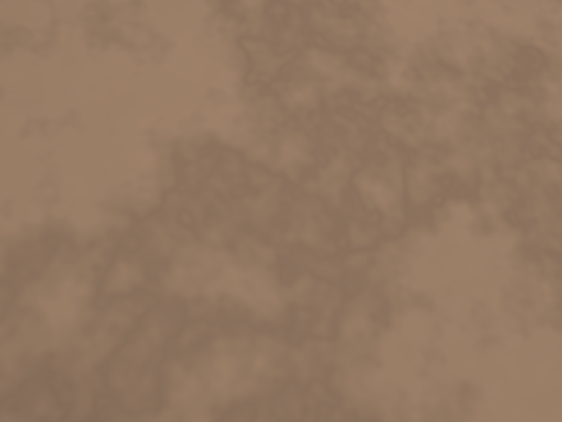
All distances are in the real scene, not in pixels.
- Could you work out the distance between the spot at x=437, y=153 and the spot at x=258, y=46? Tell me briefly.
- Looks like 0.077 meters.
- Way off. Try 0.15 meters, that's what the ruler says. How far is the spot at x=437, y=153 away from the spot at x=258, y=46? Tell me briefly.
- It's 0.15 meters, as stated.
